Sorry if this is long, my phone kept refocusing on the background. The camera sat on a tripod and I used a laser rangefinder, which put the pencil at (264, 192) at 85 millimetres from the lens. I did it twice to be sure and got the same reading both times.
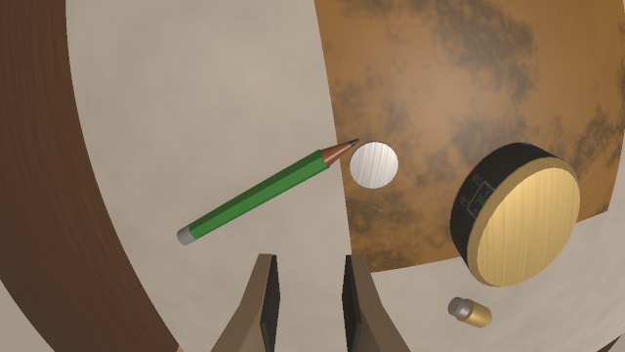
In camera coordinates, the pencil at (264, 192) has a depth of 85 millimetres.
